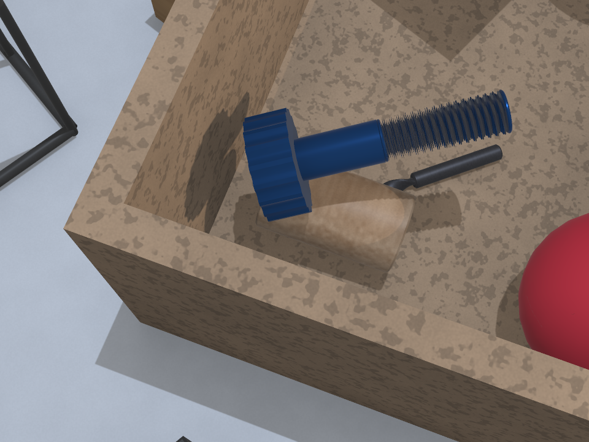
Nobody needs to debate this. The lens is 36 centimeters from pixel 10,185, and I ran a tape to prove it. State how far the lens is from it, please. 36 centimeters
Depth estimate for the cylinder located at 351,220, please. 31.3 centimeters
